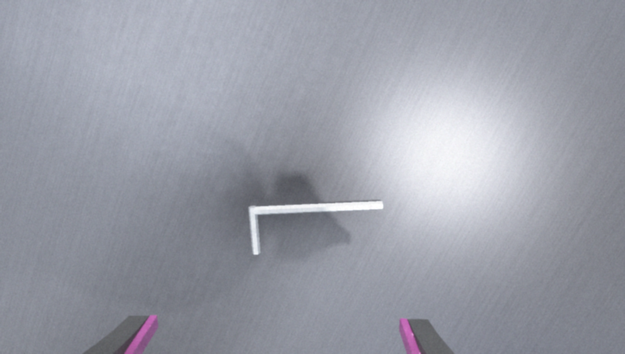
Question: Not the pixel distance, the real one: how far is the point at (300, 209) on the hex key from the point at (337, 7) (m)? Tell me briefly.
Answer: Roughly 0.081 m.

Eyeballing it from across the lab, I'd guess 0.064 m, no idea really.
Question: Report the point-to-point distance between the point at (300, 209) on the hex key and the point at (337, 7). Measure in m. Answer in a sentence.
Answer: It comes to 0.081 m.

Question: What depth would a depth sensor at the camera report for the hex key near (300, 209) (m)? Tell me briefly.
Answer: 0.168 m, roughly.

